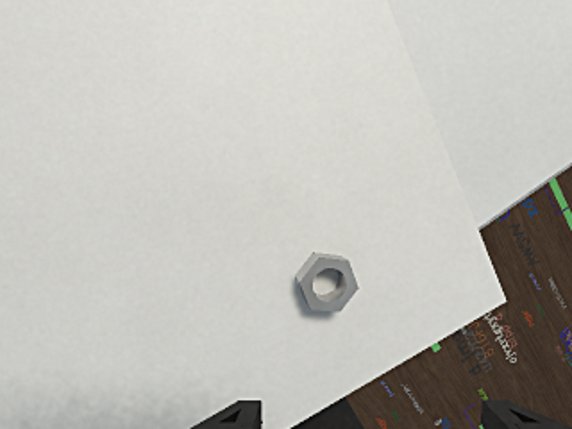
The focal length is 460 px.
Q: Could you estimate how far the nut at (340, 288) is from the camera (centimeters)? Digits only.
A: 14.2
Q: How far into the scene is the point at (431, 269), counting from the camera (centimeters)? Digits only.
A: 15.1
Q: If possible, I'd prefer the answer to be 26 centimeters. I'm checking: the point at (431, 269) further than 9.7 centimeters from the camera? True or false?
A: true
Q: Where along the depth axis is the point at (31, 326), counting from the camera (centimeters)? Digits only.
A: 13.2
